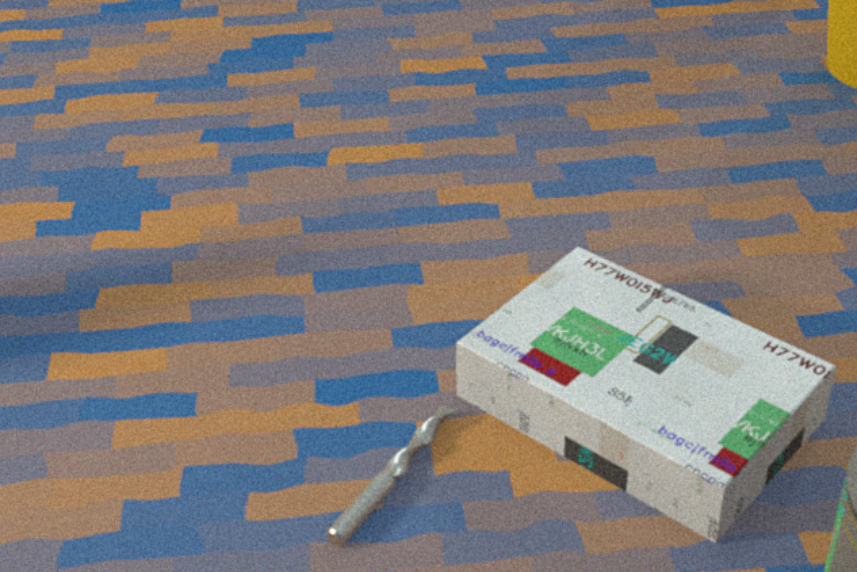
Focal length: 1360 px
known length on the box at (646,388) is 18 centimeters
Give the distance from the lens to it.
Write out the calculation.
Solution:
Physical span = 18.0 cm (as stated)
Edges: (509, 302), (787, 461)
Span in the image = sqrt((787 - 509)**2 + (461 - 302)**2) = 320 px
Distance = focal length * physical span / span in the image = 1360 * 18.0 / 320 = 76.5 cm
